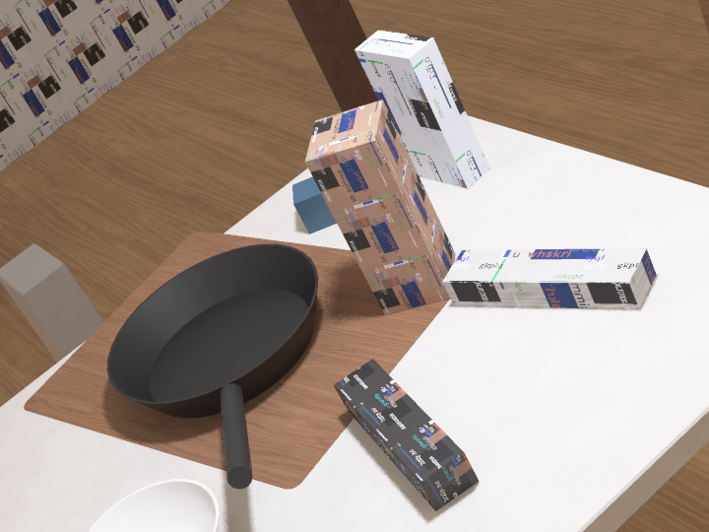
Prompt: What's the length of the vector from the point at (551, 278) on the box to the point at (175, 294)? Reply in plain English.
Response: Measured in 3D, the distance from the point at (551, 278) on the box to the point at (175, 294) is 1.5 feet.

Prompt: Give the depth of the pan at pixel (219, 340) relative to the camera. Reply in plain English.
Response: Relative to the camera, the pan at pixel (219, 340) sits at a depth of 4.9 feet.

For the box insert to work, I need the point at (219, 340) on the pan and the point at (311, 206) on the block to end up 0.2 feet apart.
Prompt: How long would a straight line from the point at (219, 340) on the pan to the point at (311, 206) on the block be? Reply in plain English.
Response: The distance from the point at (219, 340) on the pan to the point at (311, 206) on the block is 0.6 feet.

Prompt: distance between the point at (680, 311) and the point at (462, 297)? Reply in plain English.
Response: The segment joining the point at (680, 311) and the point at (462, 297) has a length of 0.7 feet.

